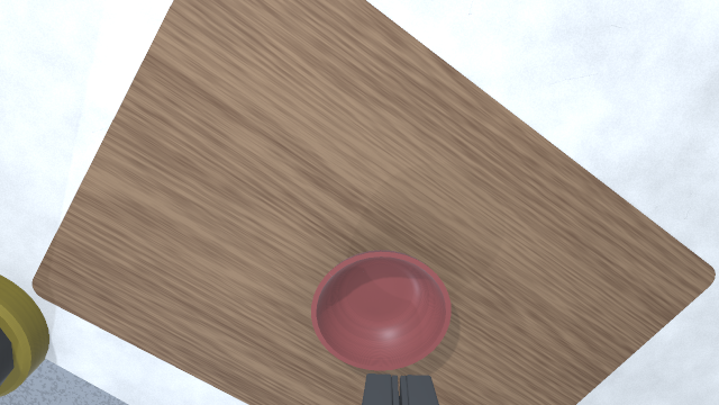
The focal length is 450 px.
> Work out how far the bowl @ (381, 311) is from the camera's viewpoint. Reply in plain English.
The camera is 0.282 meters from the bowl @ (381, 311).
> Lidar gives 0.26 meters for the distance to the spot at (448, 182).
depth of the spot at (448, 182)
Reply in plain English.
I'll go with the given 0.26 meters.
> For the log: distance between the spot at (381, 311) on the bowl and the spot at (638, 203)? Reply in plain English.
I get 0.166 meters.
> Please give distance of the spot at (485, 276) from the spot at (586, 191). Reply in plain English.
0.077 meters
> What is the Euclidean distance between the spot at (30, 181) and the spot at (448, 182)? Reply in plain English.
Straight line: 0.241 meters.
